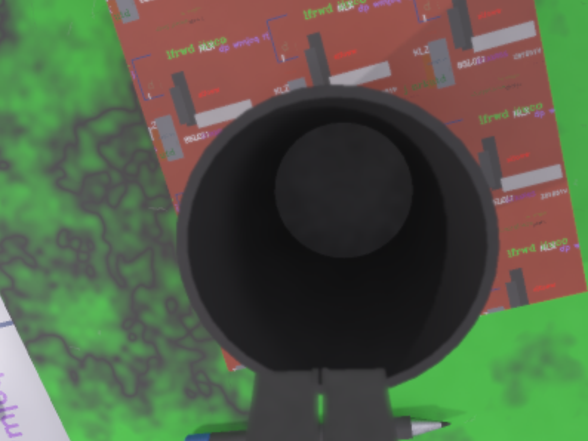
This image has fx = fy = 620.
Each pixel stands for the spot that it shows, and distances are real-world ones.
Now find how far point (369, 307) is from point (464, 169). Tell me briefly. 67 mm or so.
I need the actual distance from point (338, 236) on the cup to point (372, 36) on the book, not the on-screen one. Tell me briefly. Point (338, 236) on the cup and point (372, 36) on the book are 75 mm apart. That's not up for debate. I'll go with the given 75 mm.
